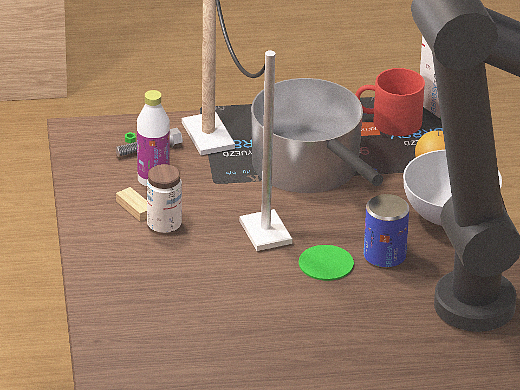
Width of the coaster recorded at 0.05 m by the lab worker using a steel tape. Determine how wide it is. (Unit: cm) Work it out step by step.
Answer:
True size = 5.0 cm, as given
No estimate is needed, so the answer is 5.0 cm.
